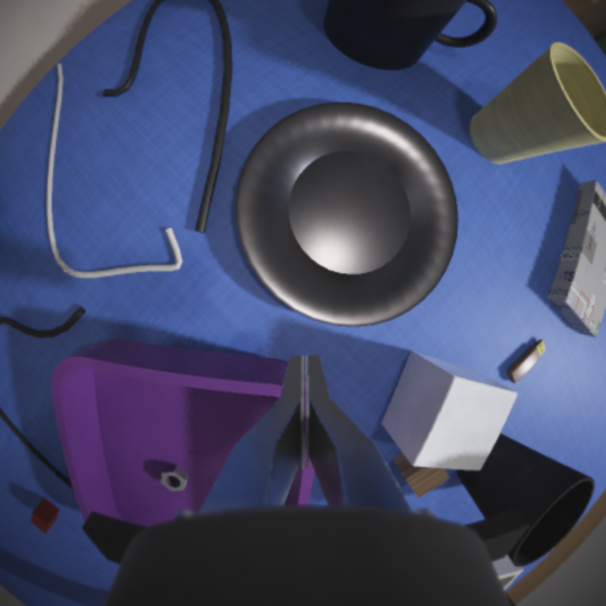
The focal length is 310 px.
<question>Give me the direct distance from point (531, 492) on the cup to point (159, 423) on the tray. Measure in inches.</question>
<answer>10.8in</answer>
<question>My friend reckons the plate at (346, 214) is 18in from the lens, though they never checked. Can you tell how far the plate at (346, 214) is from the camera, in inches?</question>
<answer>7.9in</answer>
